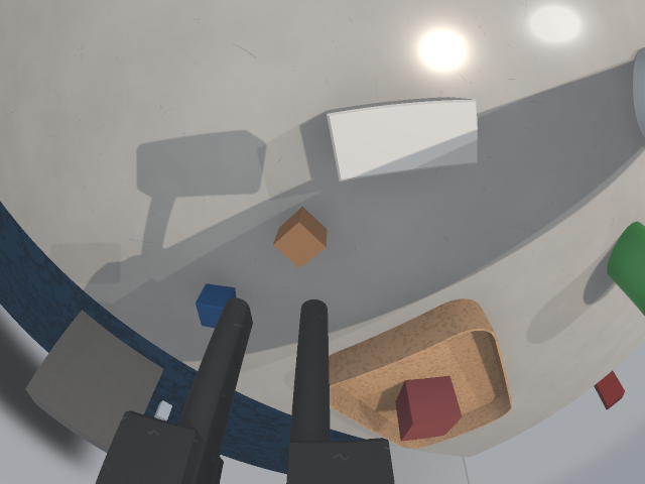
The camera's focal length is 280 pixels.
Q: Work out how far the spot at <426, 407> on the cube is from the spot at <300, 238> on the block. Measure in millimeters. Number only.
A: 210
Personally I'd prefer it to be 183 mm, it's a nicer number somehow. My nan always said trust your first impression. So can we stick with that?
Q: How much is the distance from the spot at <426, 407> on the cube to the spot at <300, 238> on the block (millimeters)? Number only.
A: 210
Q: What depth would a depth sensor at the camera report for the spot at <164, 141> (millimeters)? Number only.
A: 142
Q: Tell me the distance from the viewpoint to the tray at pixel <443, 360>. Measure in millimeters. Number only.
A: 234
